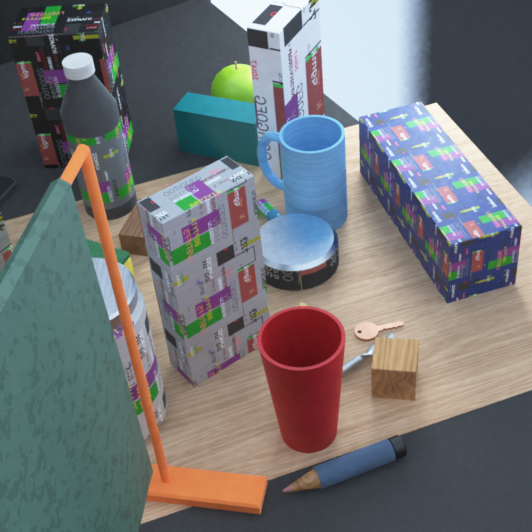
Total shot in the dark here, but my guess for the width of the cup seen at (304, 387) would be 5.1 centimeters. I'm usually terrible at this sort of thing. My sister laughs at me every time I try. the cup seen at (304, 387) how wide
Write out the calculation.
Distance from the camera ≈ 77.1 cm
Opposite edges: (269, 388), (342, 370)
Span in pixels = sqrt((342 - 269)^2 + (388 - 370)^2) = 75 px
Focal length ≈ 990 px
True span = distance from the camera * span in pixels / focal length = 77.1 * 75 / 990 = 5.8 cm
